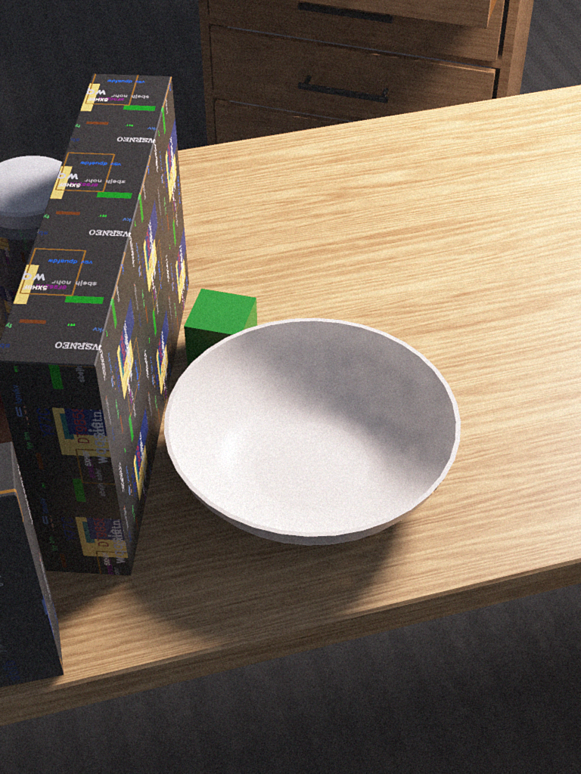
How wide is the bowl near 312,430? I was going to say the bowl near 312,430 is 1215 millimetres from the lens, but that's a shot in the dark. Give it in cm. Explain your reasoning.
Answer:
Depth ≈ 79.0 cm
Opposite edges: (164, 431), (459, 431)
Size in the image = 459 - 164 = 295 px
Focal length ≈ 1200 px
Real size = depth × size in the image / focal length = 79.0 × 295 / 1200 = 19.4 cm
